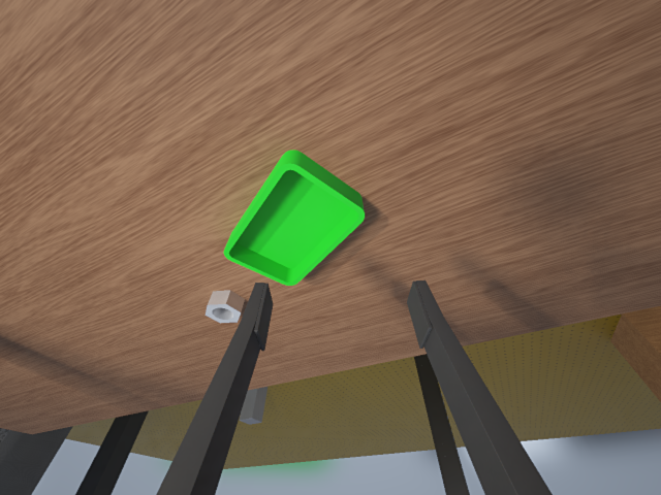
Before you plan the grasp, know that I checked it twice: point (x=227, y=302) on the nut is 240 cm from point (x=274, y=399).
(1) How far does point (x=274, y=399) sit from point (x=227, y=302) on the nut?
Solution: 240 cm
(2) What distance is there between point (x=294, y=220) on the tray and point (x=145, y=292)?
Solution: 18.4 cm
